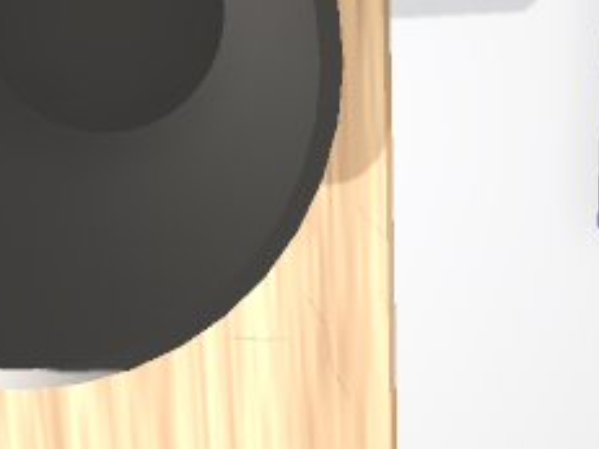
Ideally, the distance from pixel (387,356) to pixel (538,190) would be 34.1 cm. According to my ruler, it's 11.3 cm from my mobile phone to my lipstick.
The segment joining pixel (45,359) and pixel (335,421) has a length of 13.1 cm.
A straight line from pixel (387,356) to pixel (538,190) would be 80 cm long.
